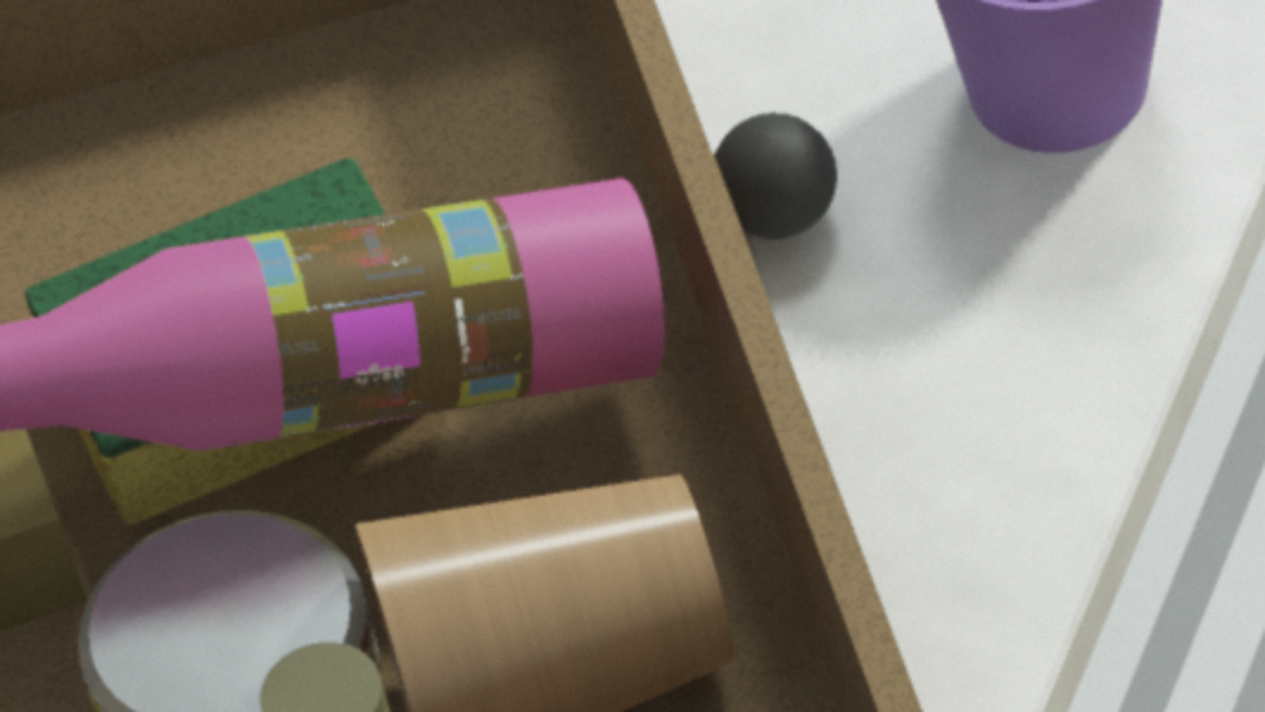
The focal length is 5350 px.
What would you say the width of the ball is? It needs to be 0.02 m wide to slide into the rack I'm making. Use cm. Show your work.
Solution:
Depth ≈ 165.3 cm
Endpoints: (730, 192), (832, 153)
Size in pixels = sqrt((832 - 730)^2 + (192 - 153)^2) = 109 px
Physical size = depth * size in pixels / focal length = 165.3 * 109 / 5350 = 3.4 cm
